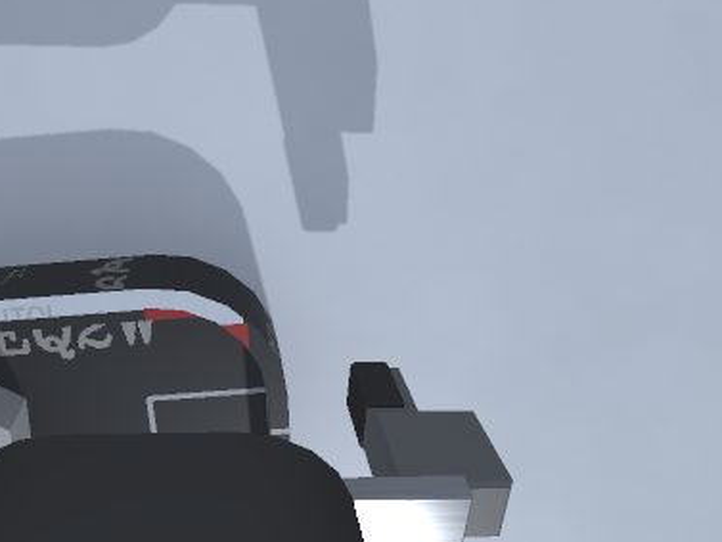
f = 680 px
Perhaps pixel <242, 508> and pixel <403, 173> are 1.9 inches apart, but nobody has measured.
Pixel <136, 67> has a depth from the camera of 6.4 inches.
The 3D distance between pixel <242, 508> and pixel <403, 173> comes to 4.4 inches.
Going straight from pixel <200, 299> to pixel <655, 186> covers 4.9 inches.
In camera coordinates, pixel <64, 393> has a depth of 7.3 inches.
